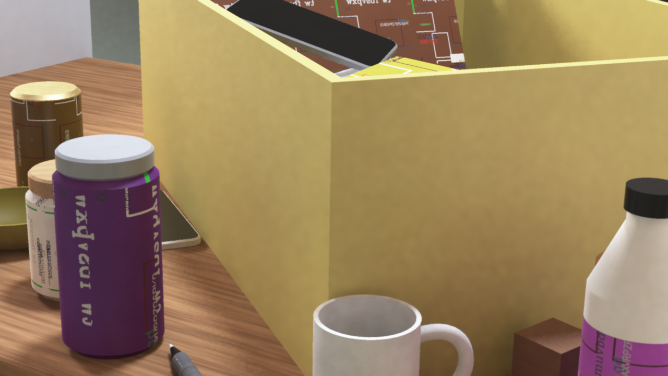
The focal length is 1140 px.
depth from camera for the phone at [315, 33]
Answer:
I'd estimate 105.8 centimetres.
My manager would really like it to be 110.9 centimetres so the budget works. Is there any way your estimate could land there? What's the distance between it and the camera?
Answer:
About 105.8 centimetres.
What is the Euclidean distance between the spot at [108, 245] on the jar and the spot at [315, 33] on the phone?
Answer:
Estimated: 35.6 centimetres.
